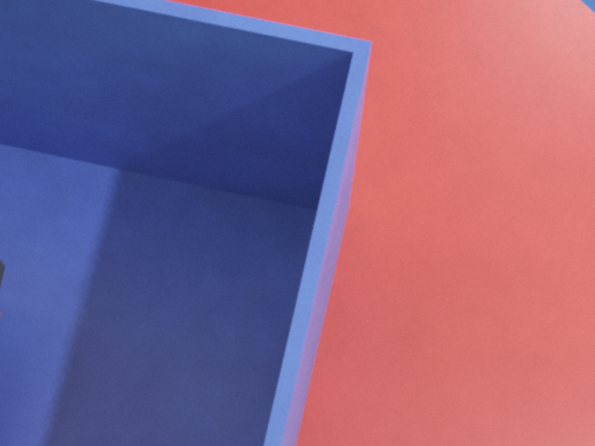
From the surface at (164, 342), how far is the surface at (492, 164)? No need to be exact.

17 cm.

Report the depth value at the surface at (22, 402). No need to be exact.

72 cm.

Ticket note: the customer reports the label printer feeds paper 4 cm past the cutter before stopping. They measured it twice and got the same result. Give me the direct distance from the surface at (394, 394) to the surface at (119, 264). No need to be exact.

13 cm.

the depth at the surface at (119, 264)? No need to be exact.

75 cm.

